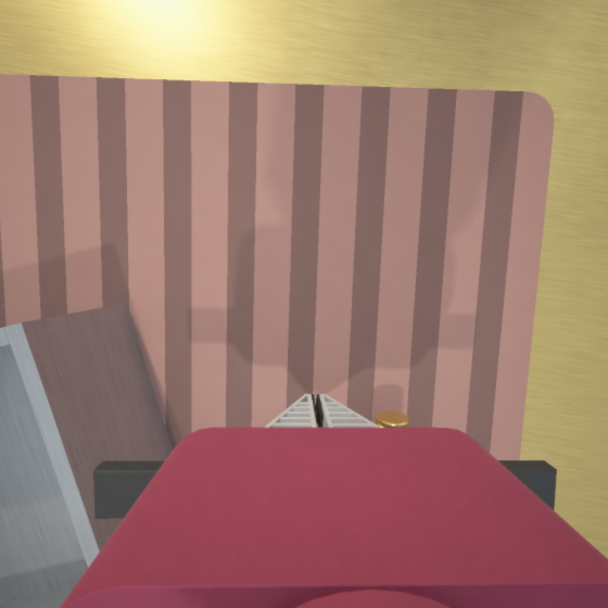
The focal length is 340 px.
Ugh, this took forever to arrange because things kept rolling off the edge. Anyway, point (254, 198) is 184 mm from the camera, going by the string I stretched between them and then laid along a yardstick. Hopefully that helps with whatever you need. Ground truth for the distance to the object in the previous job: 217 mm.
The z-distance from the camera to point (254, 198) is 184 mm.
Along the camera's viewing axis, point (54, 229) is 186 mm out.
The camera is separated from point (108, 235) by 186 mm.
